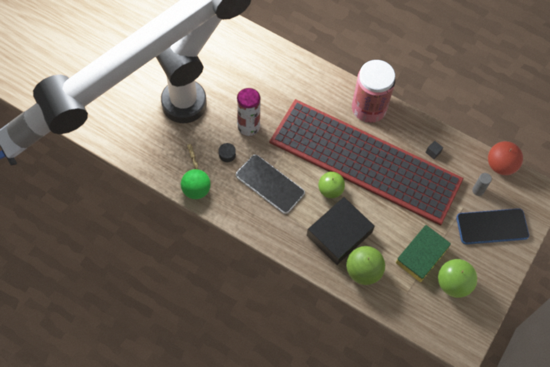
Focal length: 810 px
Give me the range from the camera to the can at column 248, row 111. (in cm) 179
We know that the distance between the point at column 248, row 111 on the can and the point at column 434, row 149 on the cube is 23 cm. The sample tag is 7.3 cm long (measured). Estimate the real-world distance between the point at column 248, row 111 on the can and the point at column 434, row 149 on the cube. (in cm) 23
